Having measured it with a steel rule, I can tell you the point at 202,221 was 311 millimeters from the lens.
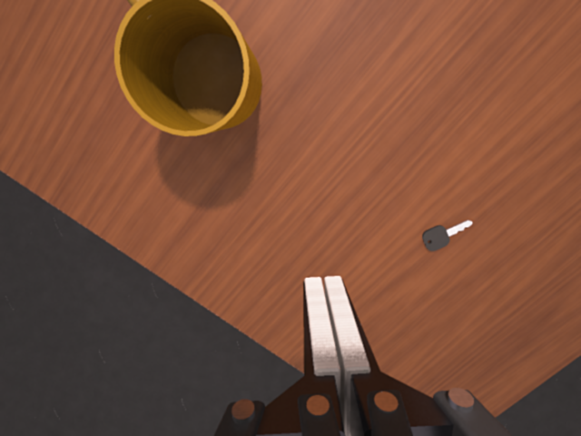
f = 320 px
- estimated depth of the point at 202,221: 311 millimeters.
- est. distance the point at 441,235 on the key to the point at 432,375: 178 millimeters.
